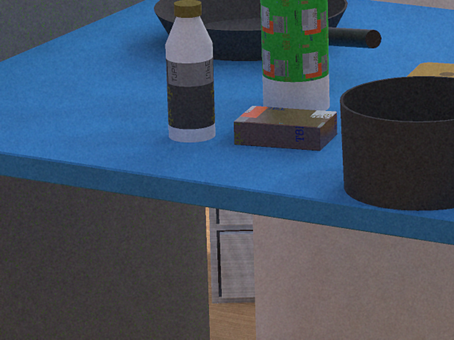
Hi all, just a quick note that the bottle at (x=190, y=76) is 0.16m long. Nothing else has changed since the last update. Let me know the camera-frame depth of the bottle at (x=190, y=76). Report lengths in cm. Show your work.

True size = 16.0 cm (from the question)
Edge pixels: (187, 0), (192, 141)
Apparent size = √((192 - 187)² + (141 - 0)²) = 141 px
Focal length ≈ 2820 px
Distance = focal length · true size / apparent size = 2820 · 16.0 / 141 = 320.0 cm
